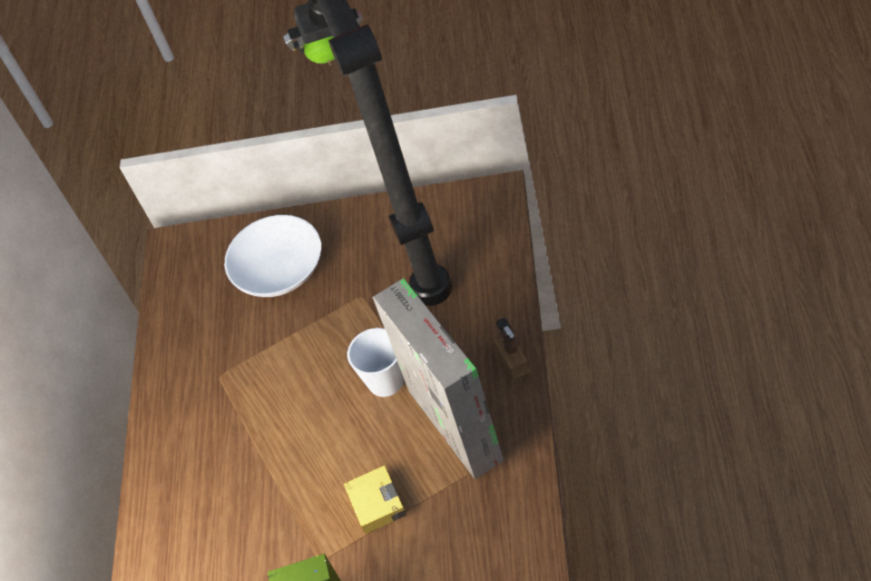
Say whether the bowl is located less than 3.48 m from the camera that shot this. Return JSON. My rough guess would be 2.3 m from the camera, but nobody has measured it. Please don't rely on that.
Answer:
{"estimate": true}
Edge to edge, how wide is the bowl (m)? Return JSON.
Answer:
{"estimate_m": 0.18}
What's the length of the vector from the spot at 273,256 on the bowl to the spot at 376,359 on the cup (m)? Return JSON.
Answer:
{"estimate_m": 0.33}
